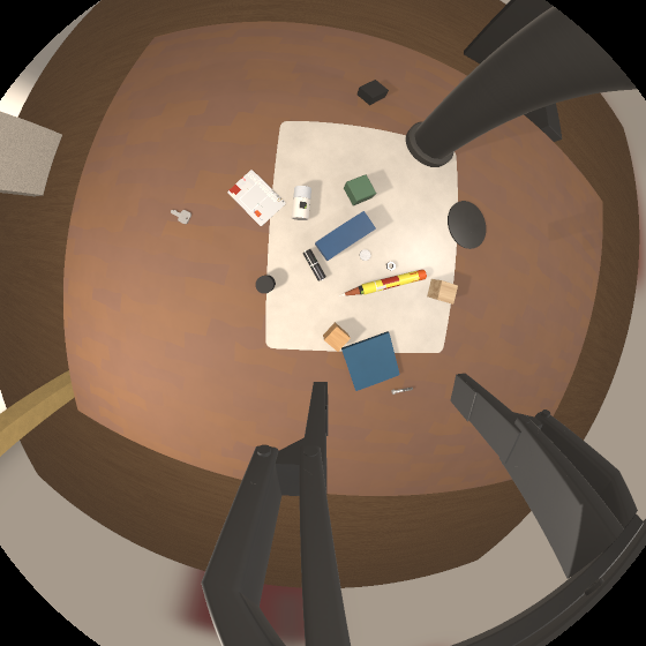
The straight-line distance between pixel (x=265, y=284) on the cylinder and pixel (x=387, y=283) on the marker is 184 millimeters.
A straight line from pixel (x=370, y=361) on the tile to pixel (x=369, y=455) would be 230 millimeters long.
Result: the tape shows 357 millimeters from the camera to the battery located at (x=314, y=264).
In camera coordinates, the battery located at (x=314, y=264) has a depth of 357 millimeters.
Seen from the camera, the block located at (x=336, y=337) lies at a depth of 370 millimeters.
